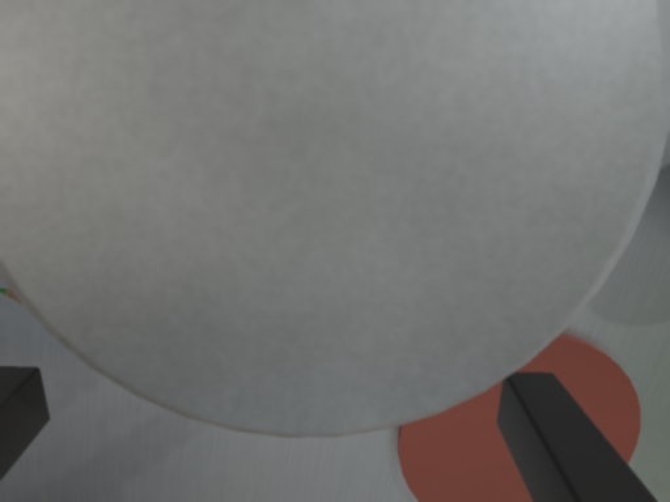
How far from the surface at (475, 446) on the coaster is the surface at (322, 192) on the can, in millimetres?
176
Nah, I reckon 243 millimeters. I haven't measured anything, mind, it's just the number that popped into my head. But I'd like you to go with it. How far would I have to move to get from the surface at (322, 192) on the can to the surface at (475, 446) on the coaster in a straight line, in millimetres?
176
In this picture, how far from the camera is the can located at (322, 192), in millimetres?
50
